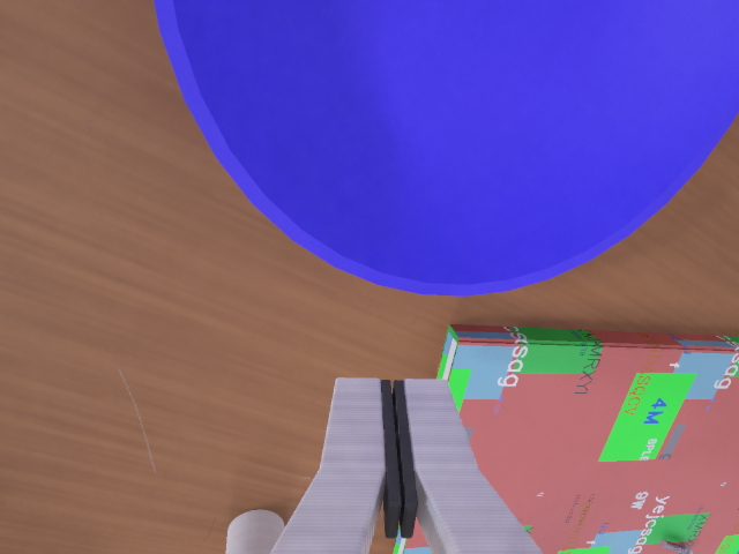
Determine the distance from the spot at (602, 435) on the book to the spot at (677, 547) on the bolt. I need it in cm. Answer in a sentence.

The segment joining the spot at (602, 435) on the book and the spot at (677, 547) on the bolt has a length of 8.3 centimeters.

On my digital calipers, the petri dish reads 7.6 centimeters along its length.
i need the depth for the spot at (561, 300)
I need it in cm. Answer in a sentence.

The camera sees the spot at (561, 300) at a depth of 15.2 centimeters.

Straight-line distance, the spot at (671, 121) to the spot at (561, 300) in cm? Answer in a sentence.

The Euclidean distance from the spot at (671, 121) to the spot at (561, 300) measures 6.1 centimeters.

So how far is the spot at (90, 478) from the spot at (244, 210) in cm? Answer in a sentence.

The 3D distance between the spot at (90, 478) and the spot at (244, 210) comes to 9.8 centimeters.

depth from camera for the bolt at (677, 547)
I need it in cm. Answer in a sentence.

The depth of the bolt at (677, 547) is 20.1 centimeters.

